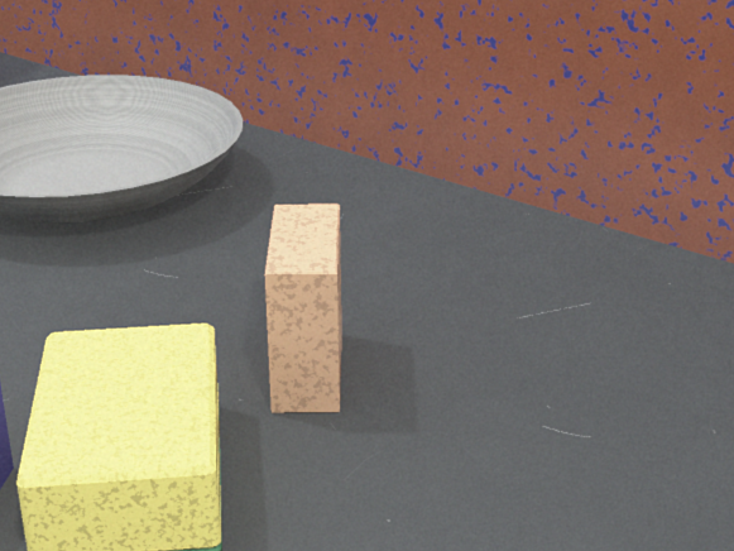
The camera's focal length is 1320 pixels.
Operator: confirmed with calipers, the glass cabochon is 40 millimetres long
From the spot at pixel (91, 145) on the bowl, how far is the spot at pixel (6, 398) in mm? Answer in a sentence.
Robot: A straight line from the spot at pixel (91, 145) on the bowl to the spot at pixel (6, 398) would be 273 millimetres long.
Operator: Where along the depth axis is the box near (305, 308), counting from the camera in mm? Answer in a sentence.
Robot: Along the camera's viewing axis, the box near (305, 308) is 529 millimetres out.
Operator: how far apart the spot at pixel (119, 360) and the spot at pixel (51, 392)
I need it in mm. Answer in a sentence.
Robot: The segment joining the spot at pixel (119, 360) and the spot at pixel (51, 392) has a length of 31 millimetres.
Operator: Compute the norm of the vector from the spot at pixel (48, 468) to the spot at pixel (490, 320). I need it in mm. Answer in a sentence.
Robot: As the crow flies, the spot at pixel (48, 468) to the spot at pixel (490, 320) is 243 millimetres.
